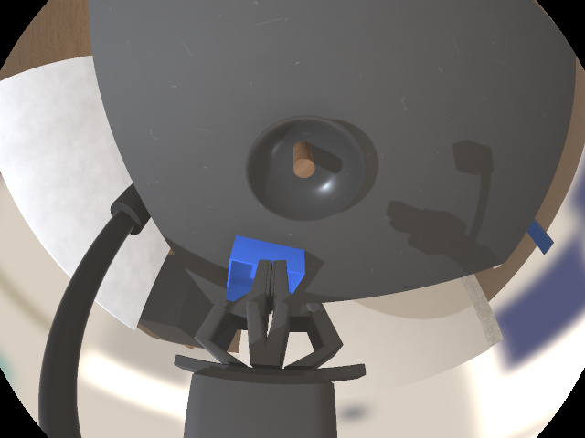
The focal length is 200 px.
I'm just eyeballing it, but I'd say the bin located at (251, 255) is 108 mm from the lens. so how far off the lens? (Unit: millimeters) Around 350 mm
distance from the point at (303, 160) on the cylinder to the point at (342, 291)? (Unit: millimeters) Around 412 mm
